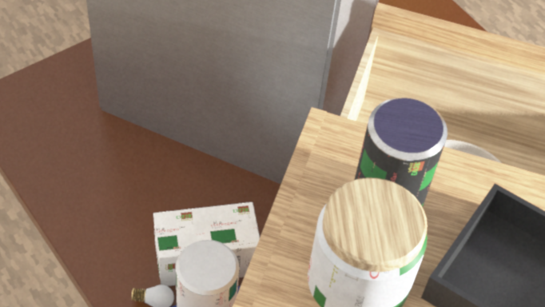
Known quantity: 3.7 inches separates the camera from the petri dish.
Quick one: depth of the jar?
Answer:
About 29.9 inches.
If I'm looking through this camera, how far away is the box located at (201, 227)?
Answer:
About 47.6 inches.
